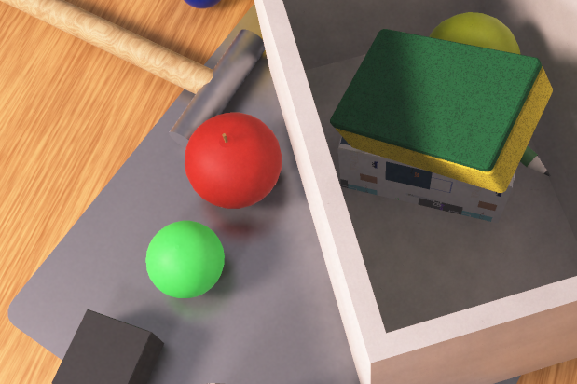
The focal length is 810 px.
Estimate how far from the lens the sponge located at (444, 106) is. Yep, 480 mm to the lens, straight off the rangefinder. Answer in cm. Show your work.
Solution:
Depth = 48.0 cm (given)
Answer: 48.0 cm
